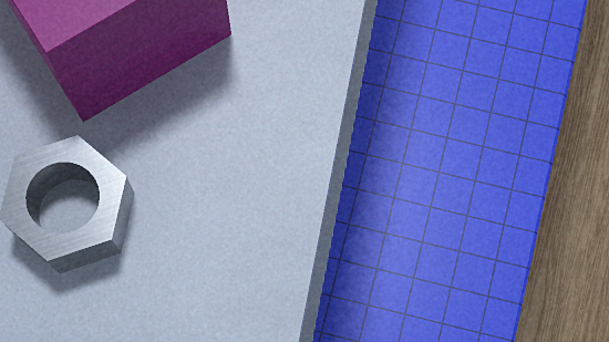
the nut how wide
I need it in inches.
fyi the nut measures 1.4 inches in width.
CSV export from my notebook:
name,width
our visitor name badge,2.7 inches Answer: The true width of the nut is 1.4 inches.
